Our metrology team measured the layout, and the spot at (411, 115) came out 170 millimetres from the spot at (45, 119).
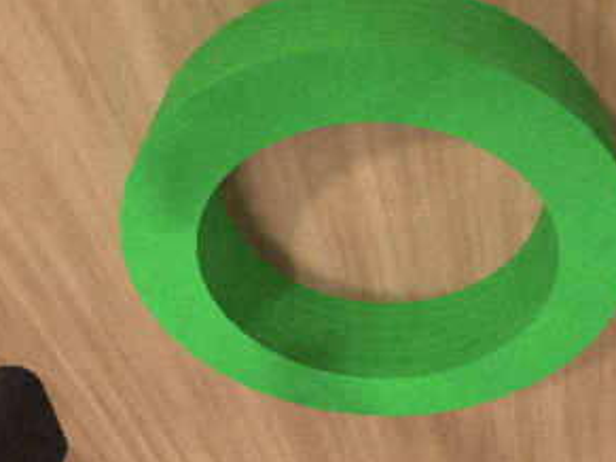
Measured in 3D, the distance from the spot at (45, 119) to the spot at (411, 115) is 170 millimetres.
